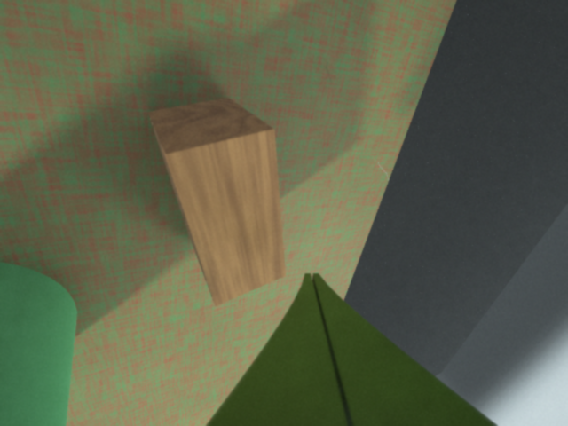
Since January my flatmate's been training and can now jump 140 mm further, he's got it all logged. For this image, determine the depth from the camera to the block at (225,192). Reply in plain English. It's 98 mm away.
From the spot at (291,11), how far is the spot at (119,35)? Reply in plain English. My estimate is 70 mm.
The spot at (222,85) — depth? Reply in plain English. Around 127 mm.
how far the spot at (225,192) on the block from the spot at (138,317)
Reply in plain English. ~122 mm
